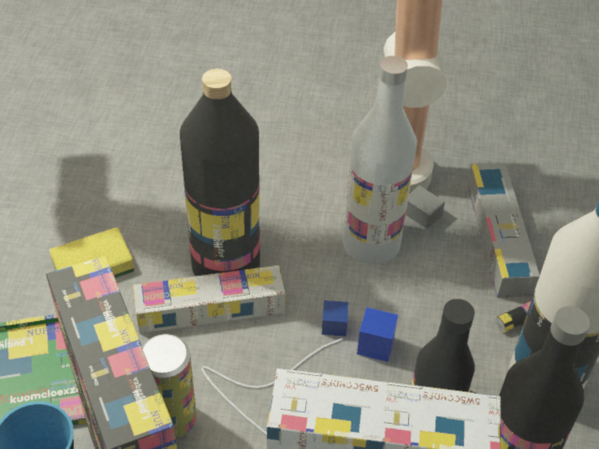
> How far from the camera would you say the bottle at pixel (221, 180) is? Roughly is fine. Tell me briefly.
Looks like 43 inches.
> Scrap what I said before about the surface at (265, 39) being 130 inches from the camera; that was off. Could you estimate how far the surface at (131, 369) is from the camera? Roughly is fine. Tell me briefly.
33 inches or so.
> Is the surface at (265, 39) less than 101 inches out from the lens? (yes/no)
Yes
